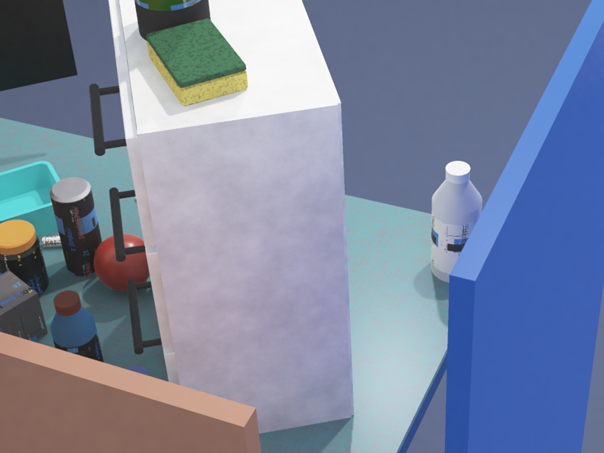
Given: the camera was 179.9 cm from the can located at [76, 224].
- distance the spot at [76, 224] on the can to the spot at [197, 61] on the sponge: 54.3 cm
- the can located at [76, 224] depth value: 179.9 cm
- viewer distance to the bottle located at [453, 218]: 173.6 cm
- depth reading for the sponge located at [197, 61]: 133.4 cm
